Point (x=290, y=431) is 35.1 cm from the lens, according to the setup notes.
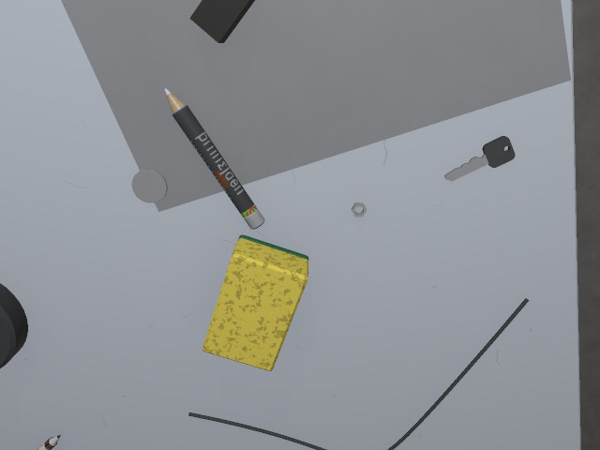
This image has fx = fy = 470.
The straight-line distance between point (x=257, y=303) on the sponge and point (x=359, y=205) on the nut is 8.3 cm.
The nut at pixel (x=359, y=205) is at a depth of 28.2 cm.
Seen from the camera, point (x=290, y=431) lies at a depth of 35.1 cm.
